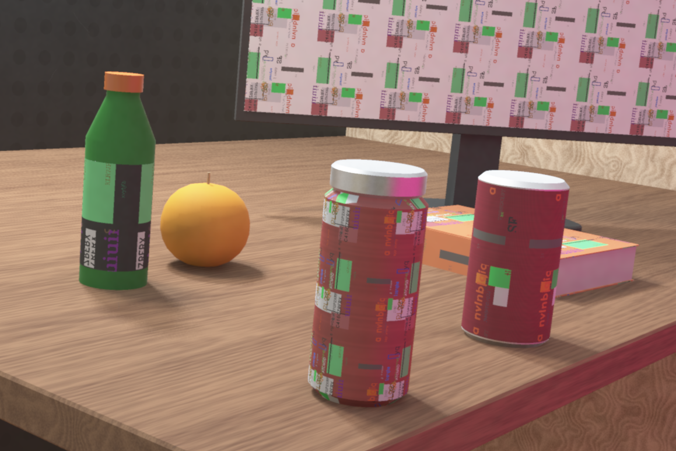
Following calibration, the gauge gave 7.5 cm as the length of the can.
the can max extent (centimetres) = 7.5
